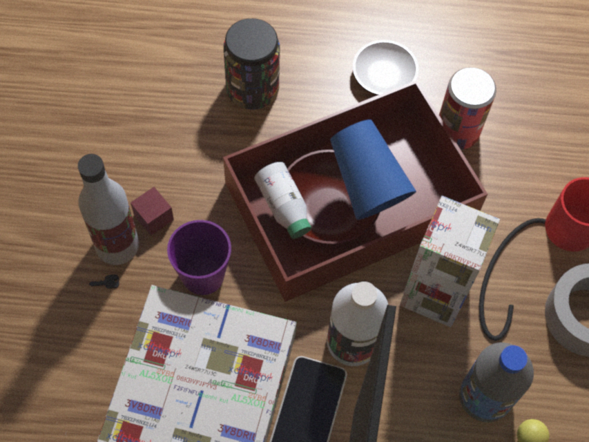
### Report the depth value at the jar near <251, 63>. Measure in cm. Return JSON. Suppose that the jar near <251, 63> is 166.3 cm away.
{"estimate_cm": 166.3}

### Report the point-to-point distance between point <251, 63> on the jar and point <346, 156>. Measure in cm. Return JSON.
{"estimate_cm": 23.6}

